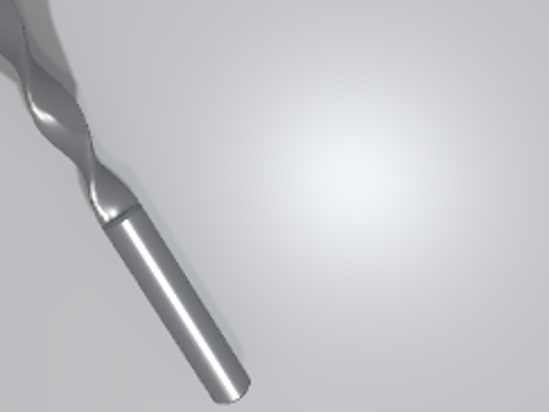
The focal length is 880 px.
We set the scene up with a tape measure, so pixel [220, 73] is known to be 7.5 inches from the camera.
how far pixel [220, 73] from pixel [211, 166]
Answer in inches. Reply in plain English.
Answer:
It comes to 0.8 inches.
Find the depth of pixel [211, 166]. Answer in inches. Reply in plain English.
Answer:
Depth: 7.7 inches.
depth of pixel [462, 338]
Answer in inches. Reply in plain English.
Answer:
8.6 inches.
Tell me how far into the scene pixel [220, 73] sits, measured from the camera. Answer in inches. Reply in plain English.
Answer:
7.5 inches from the camera.
